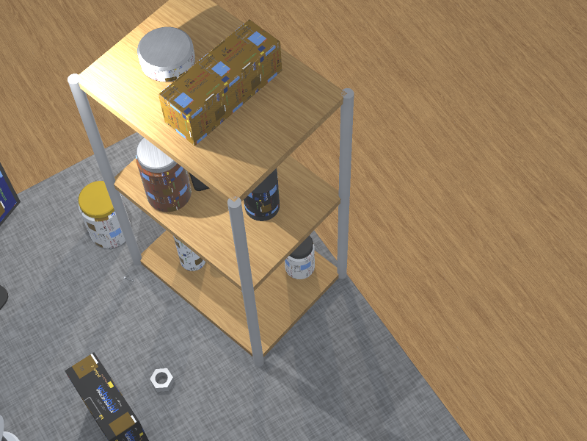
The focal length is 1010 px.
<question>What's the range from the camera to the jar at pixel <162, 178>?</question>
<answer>167 centimetres</answer>
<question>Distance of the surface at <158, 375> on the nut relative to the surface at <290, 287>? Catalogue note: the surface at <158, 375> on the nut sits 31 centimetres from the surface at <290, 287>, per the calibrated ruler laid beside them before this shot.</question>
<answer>31 centimetres</answer>
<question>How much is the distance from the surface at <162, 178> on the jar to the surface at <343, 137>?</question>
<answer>31 centimetres</answer>
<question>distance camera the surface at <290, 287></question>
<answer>200 centimetres</answer>
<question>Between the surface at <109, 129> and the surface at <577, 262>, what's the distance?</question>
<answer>154 centimetres</answer>
